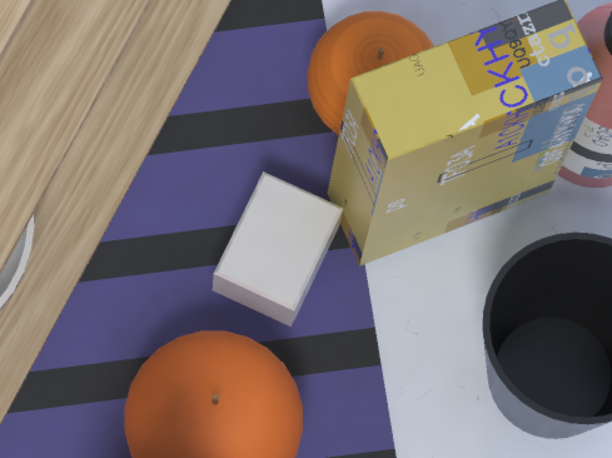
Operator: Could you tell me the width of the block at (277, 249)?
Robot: It's about 0.04 m across.
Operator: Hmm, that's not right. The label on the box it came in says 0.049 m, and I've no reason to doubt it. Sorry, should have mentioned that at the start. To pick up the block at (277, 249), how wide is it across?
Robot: 0.049 m
